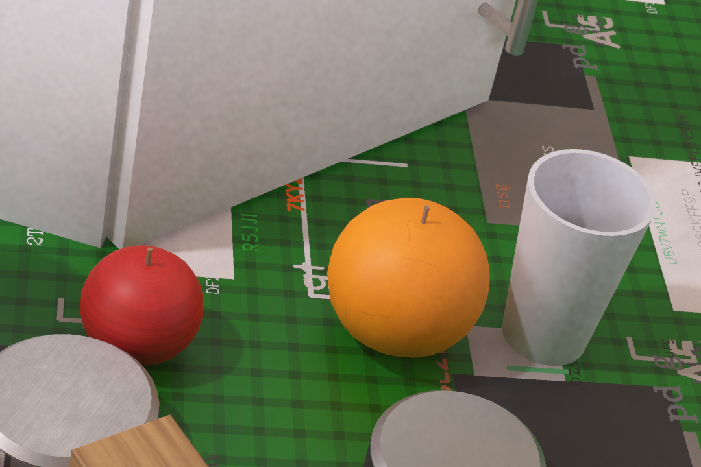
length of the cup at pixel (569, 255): 11 centimeters
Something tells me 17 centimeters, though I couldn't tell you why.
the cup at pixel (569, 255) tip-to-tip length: 11 centimeters
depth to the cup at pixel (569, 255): 93 centimeters
